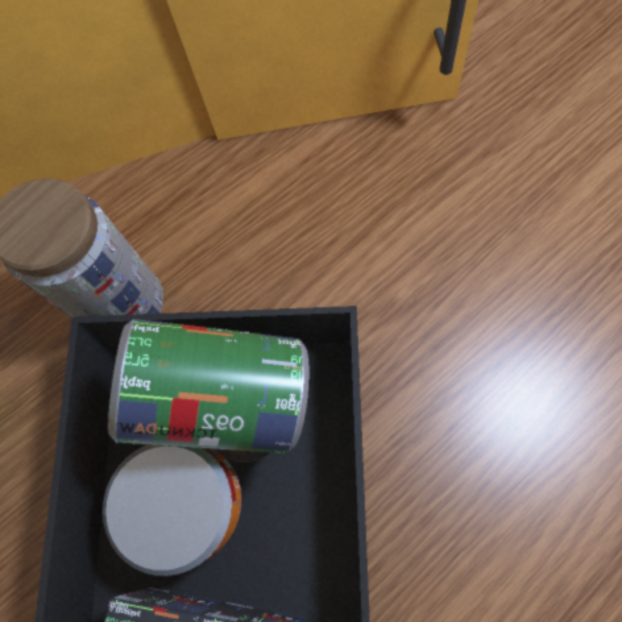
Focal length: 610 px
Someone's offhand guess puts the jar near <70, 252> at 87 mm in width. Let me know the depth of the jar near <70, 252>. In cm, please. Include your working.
Actual span: about 6.3 cm
Opposite edges: (36, 292), (114, 227)
Span in pixels = sqrt((114 - 36)^2 + (292 - 227)^2) = 102 px
Depth = focal length * actual span / span in pixels = 610 * 6.3 / 102 = 37.7 cm
